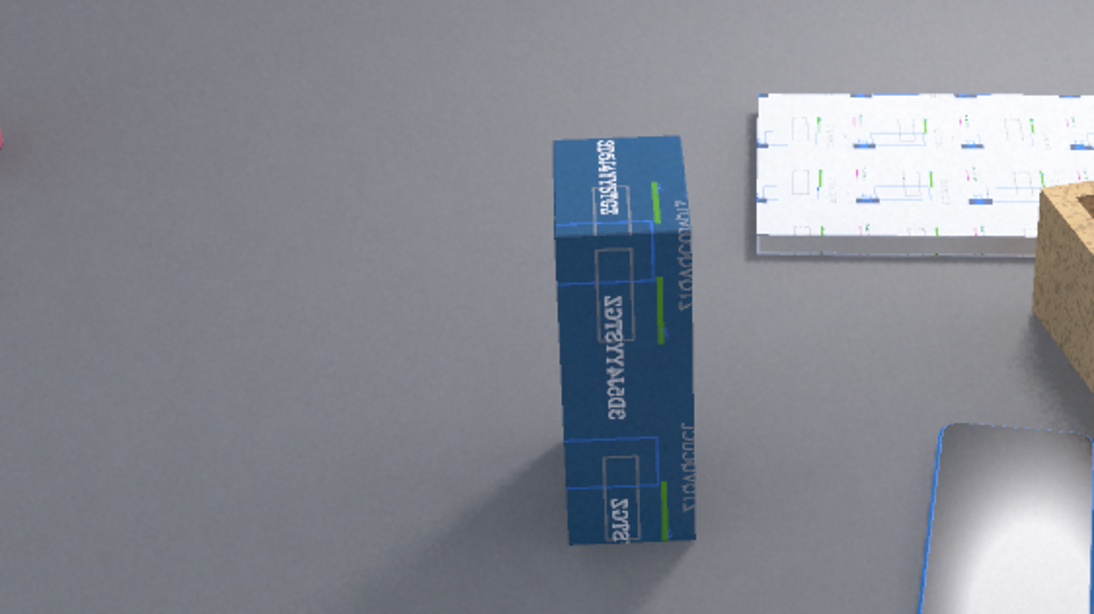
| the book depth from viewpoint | 1381mm |
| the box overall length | 187mm |
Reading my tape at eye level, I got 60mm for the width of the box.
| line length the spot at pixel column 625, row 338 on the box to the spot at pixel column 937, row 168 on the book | 394mm |
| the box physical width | 60mm |
